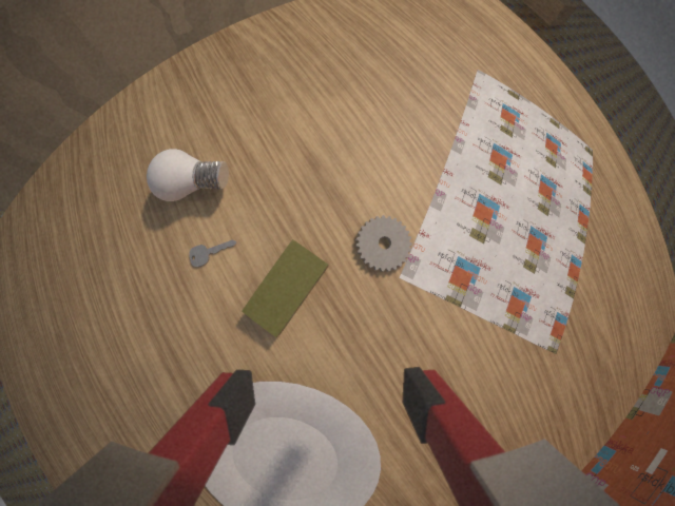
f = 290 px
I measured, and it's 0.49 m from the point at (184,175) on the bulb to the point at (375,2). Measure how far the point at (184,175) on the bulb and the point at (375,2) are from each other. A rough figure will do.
0.49 m
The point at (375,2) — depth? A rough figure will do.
0.41 m
